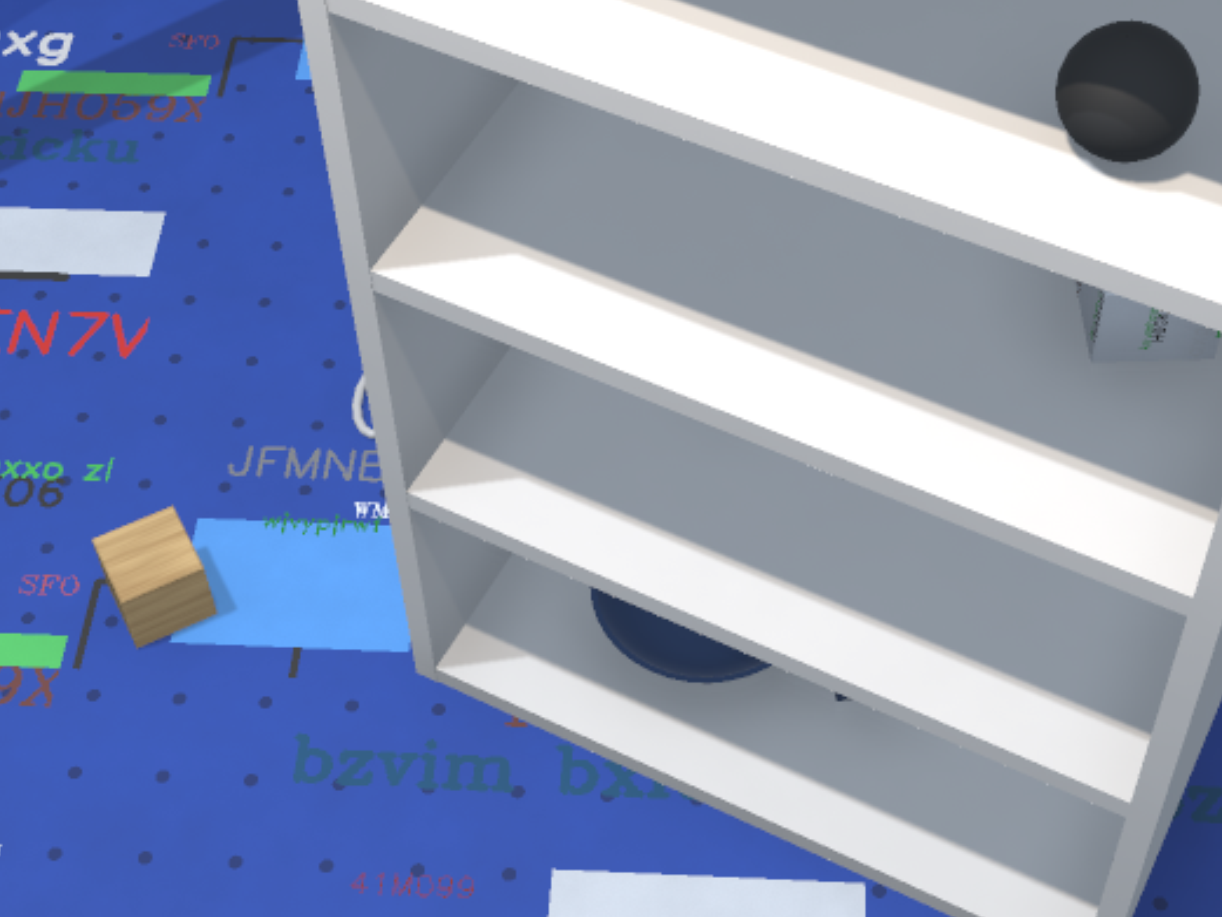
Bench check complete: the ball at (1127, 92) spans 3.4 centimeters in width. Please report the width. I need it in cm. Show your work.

Real size = 3.4 cm (your figure)
No estimate is needed, so the answer is 3.4 cm.
